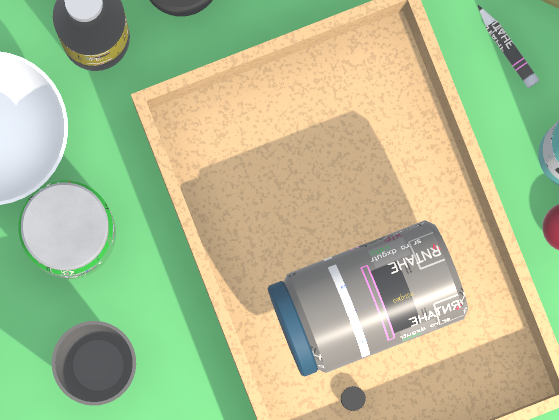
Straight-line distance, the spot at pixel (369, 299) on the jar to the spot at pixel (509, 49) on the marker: 28cm.
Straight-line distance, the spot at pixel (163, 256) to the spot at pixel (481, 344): 29cm.
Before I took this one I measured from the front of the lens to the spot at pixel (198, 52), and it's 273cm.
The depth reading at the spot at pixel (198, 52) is 273cm.
